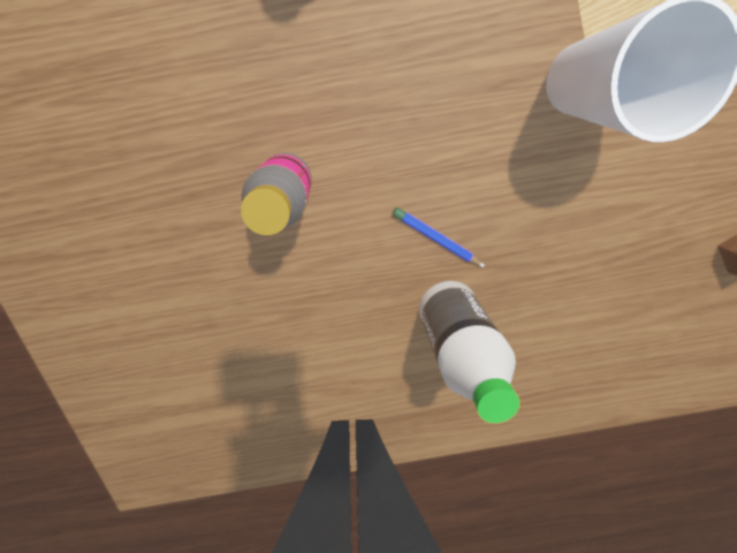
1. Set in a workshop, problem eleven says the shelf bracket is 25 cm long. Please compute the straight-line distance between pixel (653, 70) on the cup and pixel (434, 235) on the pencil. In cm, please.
approximately 20.6 cm
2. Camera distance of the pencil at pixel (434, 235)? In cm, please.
approximately 39.9 cm
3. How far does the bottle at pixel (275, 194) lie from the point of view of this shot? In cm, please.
approximately 26.4 cm
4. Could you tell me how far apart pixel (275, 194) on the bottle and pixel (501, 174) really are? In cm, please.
approximately 22.3 cm
